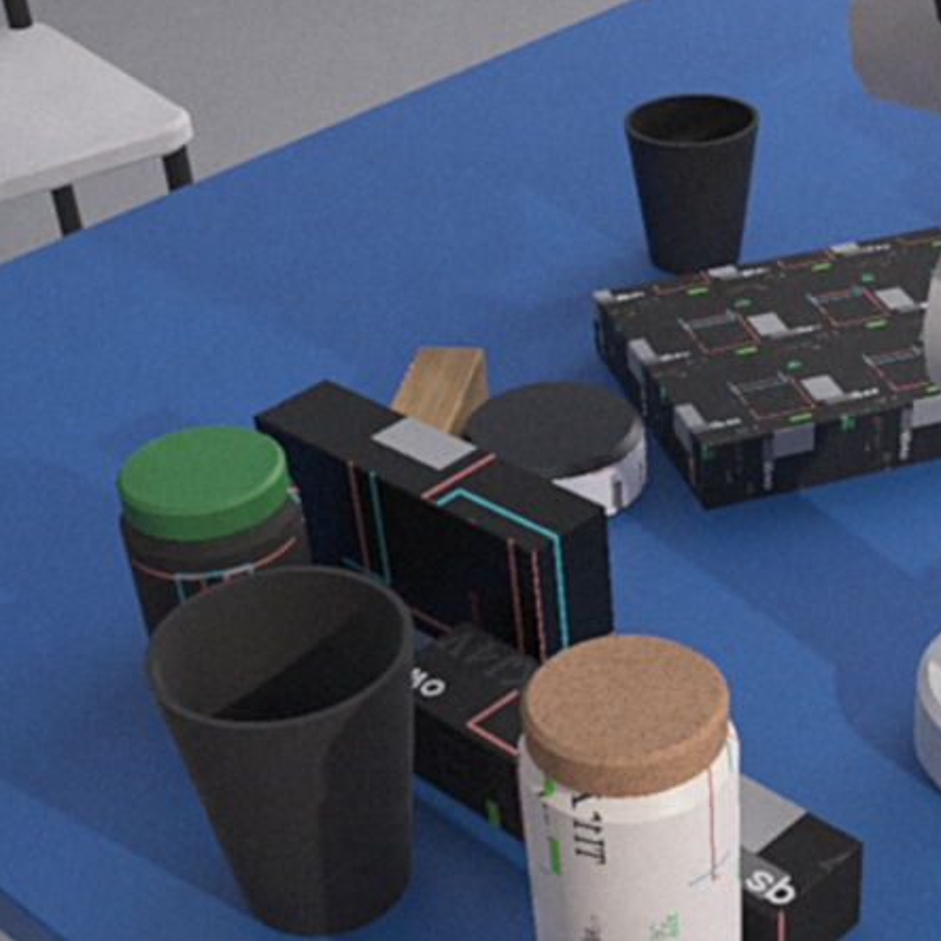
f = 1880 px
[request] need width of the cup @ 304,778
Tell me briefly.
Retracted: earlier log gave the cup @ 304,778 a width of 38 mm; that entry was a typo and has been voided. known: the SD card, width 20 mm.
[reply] Roughly 76 mm.
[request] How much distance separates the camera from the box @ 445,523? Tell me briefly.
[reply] Its depth is about 730 mm.
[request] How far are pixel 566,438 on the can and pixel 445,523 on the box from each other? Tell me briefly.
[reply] ~142 mm
